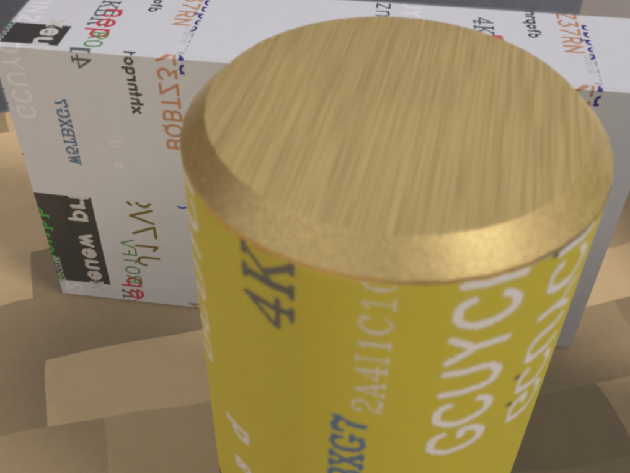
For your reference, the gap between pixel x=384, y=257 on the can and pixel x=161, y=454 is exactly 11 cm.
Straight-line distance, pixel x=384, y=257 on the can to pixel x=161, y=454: 11 cm.
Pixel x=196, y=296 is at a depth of 20 cm.
